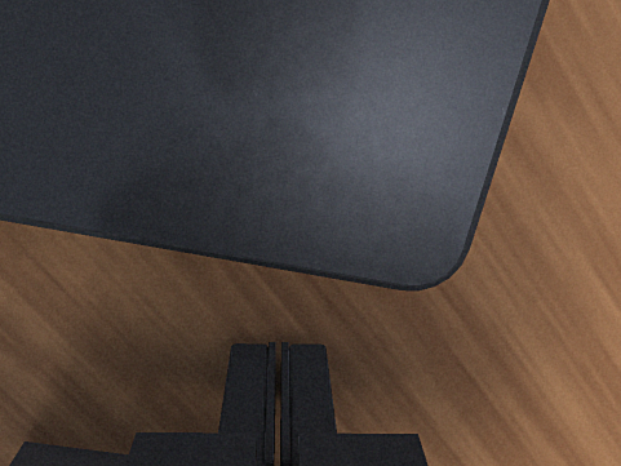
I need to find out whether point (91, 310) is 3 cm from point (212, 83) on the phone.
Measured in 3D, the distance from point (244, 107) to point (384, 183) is 3 cm.
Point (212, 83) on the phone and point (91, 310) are 5 cm apart.
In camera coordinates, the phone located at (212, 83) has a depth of 9 cm.
